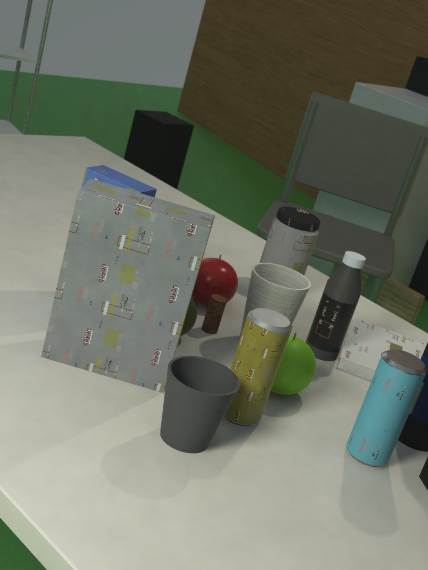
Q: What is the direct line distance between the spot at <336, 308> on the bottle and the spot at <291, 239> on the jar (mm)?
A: ~196 mm
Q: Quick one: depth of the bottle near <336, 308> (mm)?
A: ~1191 mm
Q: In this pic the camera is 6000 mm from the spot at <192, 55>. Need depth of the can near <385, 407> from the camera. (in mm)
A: ~948 mm
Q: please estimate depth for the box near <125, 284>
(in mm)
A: ~959 mm
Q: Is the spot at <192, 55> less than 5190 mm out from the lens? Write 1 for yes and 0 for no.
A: 0
